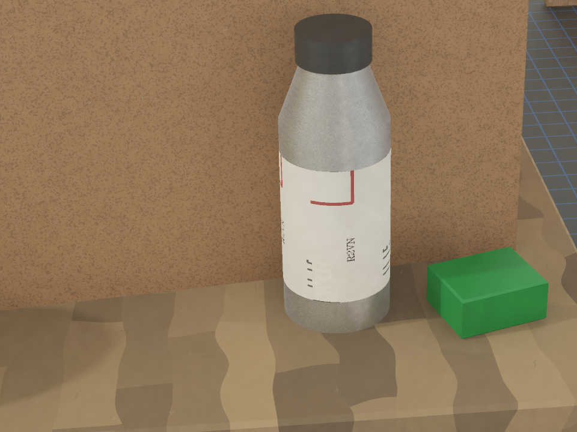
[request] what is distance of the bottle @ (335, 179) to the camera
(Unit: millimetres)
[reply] 578
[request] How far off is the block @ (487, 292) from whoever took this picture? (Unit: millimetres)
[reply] 601
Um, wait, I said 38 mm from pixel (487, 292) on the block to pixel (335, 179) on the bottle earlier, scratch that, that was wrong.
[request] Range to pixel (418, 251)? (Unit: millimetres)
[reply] 658
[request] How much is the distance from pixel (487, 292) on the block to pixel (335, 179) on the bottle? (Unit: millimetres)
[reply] 80
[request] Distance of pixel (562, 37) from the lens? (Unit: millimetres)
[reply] 3351
